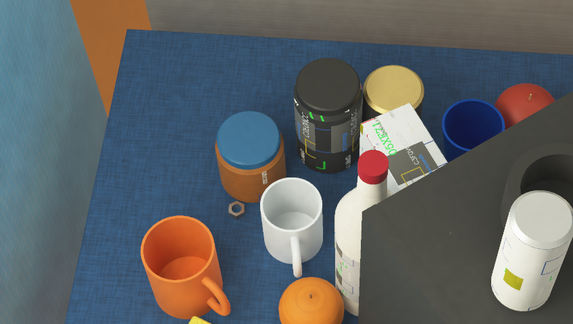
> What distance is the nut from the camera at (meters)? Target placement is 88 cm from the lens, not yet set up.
1.43
